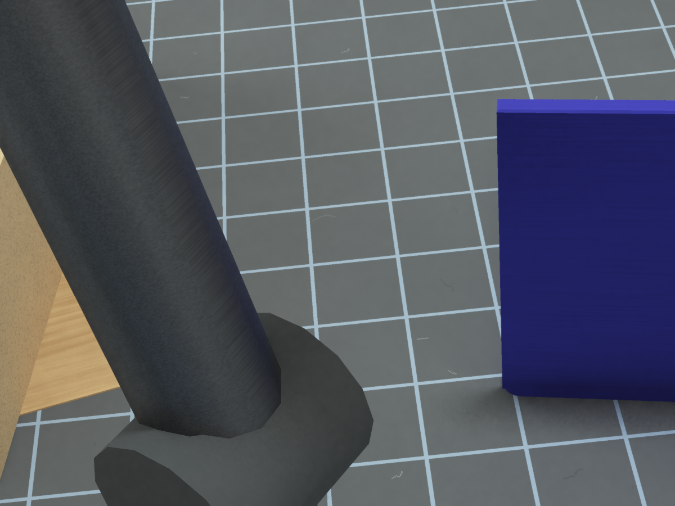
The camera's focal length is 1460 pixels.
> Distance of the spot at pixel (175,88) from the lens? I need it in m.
1.036 m
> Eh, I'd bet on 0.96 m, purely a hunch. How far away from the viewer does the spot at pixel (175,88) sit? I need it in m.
1.036 m
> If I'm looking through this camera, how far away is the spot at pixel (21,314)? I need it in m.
0.821 m
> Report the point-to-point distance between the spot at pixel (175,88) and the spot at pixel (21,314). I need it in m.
0.27 m
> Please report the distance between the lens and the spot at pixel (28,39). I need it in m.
0.417 m
